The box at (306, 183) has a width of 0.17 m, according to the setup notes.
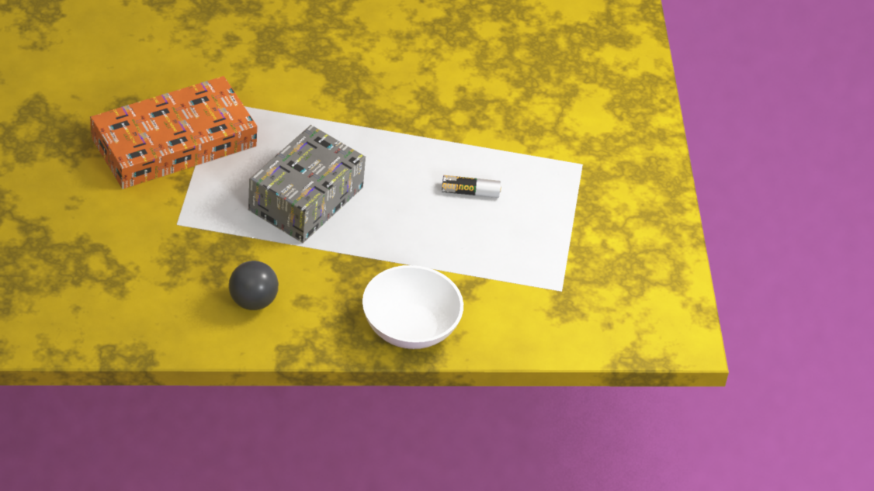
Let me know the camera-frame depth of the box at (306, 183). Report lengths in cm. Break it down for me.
True span = 17.0 cm (your figure)
Edge pixels: (265, 220), (346, 146)
Span in the image = sqrt((346 - 265)^2 + (220 - 146)^2) = 110 px
Focal length ≈ 2430 px
Distance = focal length * true span / span in the image = 2430 * 17.0 / 110 = 375.5 cm
